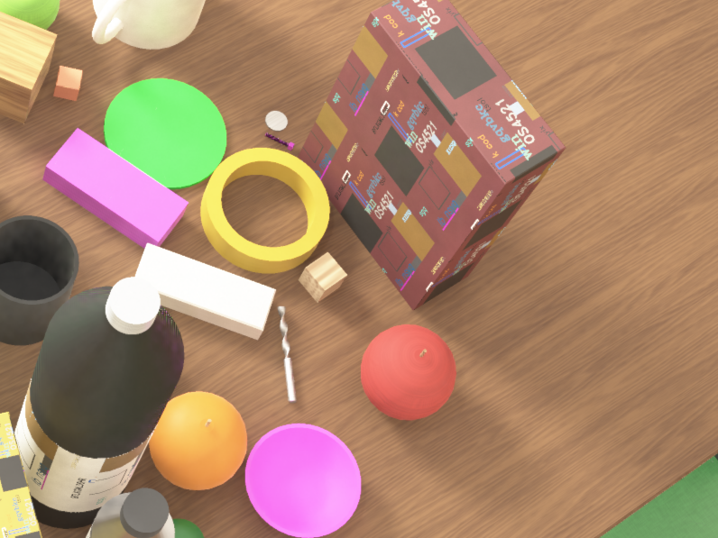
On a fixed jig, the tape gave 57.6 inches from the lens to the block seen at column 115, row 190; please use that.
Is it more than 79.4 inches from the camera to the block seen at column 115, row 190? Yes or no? No
